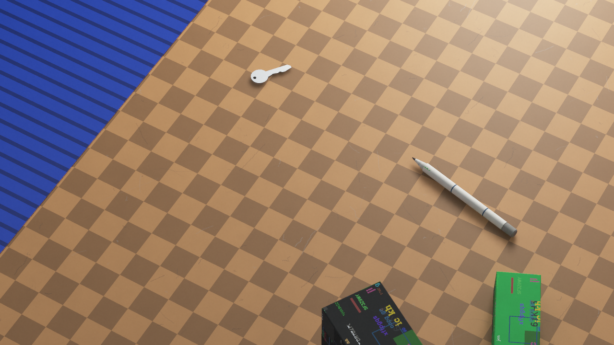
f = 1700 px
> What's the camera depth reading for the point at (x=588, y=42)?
about 197cm
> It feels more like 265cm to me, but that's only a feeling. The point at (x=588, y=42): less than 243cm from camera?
yes
